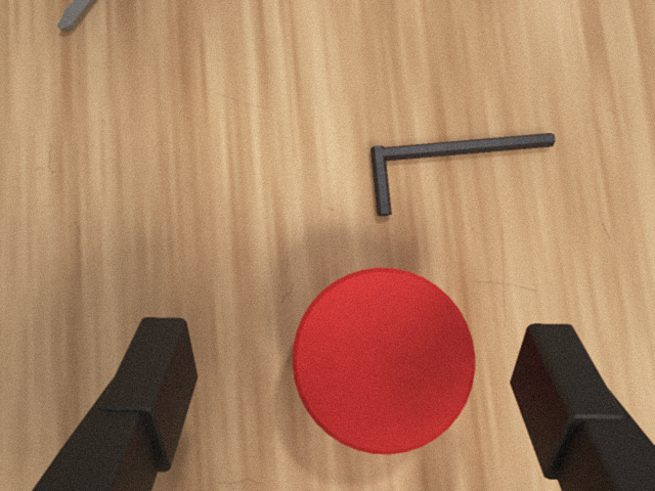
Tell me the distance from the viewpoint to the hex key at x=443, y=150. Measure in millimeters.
166 millimetres
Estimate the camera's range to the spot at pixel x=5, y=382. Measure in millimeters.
161 millimetres
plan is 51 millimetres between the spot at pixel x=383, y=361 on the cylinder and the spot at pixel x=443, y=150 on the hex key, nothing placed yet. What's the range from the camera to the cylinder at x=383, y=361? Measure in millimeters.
130 millimetres
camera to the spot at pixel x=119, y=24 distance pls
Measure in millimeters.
177 millimetres
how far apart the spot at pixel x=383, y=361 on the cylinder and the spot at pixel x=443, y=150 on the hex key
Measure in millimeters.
76 millimetres
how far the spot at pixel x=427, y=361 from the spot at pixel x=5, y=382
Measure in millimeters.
134 millimetres
